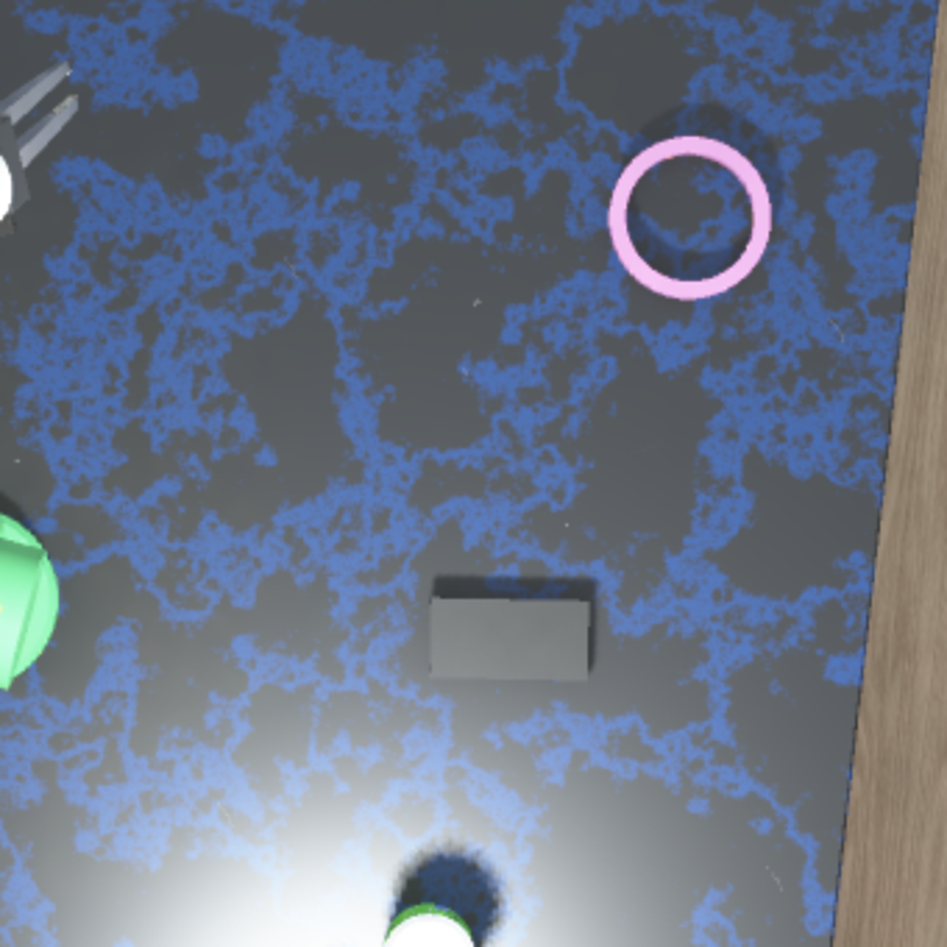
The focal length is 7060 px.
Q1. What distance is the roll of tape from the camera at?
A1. around 4.13 meters

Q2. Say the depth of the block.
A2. around 4.12 meters

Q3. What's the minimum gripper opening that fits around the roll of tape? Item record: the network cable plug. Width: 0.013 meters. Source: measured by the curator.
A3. around 0.09 meters

